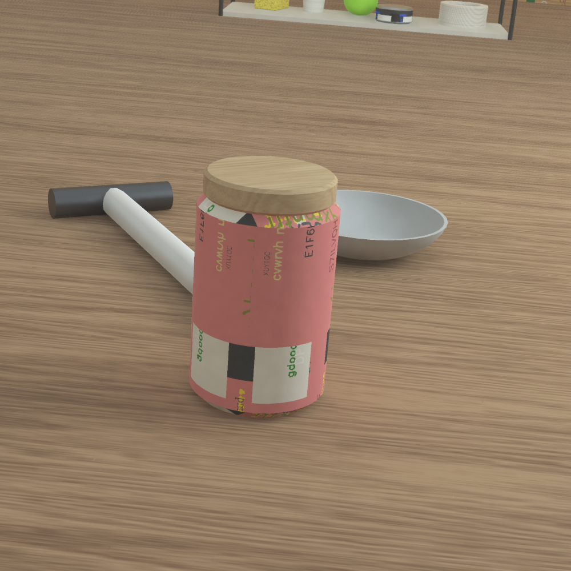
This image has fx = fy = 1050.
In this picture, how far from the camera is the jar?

58.4 centimeters.

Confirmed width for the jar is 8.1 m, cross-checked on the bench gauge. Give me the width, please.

It looks closer to 8.1 centimeters, so I'd double-check that 8.1 m.

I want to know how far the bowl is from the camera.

96.1 centimeters.

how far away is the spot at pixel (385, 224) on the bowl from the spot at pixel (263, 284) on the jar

39.5 centimeters.

